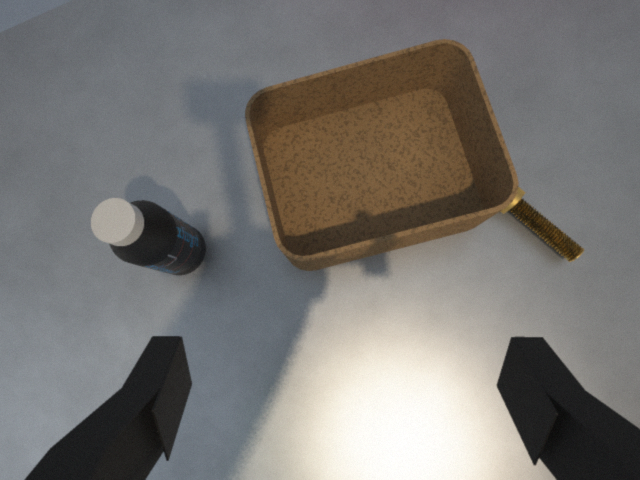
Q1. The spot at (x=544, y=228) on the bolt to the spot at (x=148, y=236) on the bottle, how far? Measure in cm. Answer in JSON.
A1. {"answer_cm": 31.6}

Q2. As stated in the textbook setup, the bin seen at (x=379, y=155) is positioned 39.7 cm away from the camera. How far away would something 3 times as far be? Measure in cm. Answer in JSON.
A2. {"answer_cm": 119.1}

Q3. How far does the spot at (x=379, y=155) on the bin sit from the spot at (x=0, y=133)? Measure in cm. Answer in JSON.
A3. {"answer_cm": 38.5}

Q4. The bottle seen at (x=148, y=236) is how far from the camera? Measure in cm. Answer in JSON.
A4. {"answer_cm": 28.8}

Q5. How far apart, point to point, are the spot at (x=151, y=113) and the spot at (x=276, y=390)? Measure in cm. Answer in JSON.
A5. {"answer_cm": 29.3}

